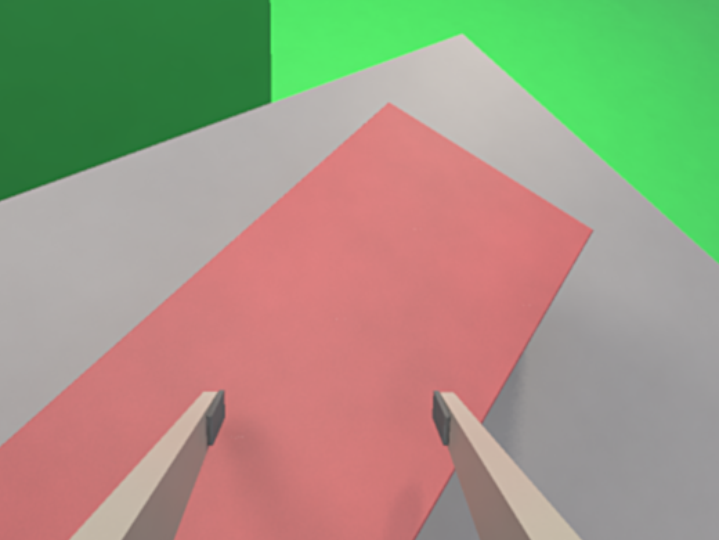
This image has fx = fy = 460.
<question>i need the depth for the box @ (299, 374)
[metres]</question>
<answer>0.164 m</answer>
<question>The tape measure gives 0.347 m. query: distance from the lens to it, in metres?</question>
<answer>0.347 m</answer>
